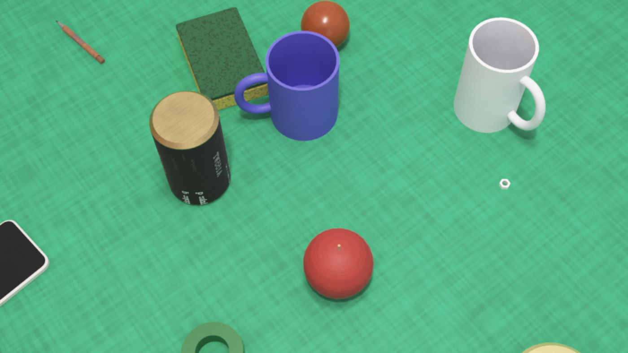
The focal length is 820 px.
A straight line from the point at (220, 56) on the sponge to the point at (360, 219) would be 246 millimeters long.
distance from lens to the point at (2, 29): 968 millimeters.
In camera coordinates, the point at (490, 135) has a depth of 891 millimeters.
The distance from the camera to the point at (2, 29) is 968 millimeters.
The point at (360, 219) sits 844 millimeters from the camera.
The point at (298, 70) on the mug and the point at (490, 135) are 221 millimeters apart.
